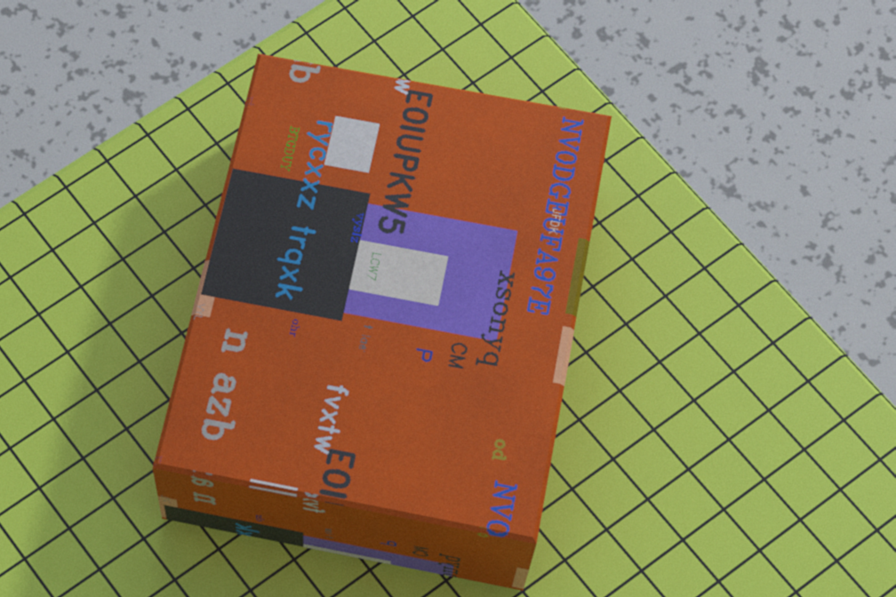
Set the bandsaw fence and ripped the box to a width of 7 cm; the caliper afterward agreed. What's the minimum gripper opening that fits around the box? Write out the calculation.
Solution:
Real size ≈ 7.0 cm (as stated)
There's nothing to calculate: the width is 7.0 cm.
